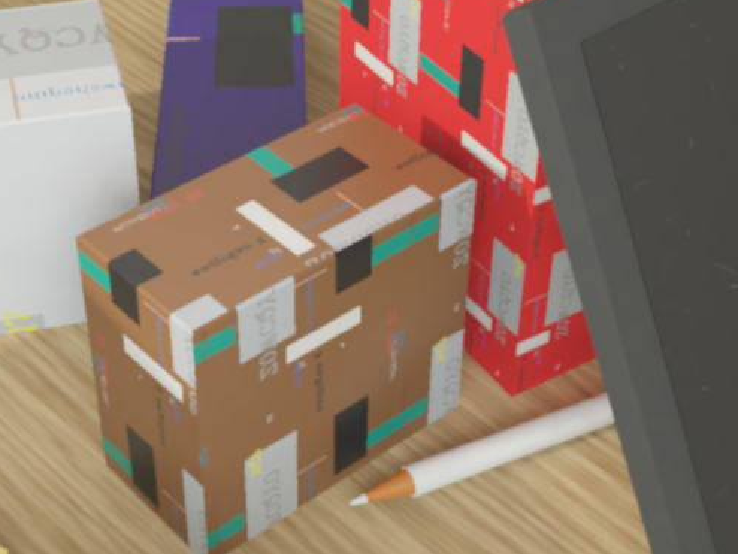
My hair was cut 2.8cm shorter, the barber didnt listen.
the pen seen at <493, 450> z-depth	43.2cm.
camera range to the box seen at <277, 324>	37.4cm.
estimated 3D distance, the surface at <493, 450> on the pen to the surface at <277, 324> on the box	8.9cm.
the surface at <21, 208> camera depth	44.7cm.
